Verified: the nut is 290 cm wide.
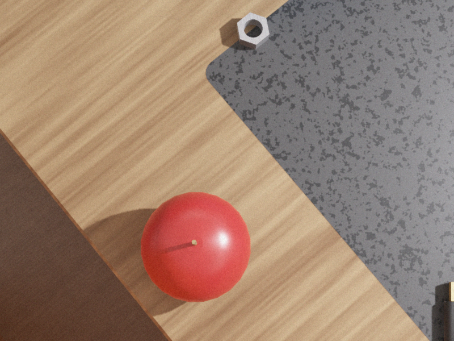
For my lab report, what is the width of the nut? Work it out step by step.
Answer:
290 cm can't be right, so I'll go by the picture.
Distance ≈ 49.9 cm
Edges: (236, 25), (268, 36)
Apparent span = √((268 − 236)² + (36 − 25)²) = 34 px
Focal length ≈ 770 px
Real span = distance × apparent span ÷ focal length = 49.9 × 34 ÷ 770 = 2.2 cm
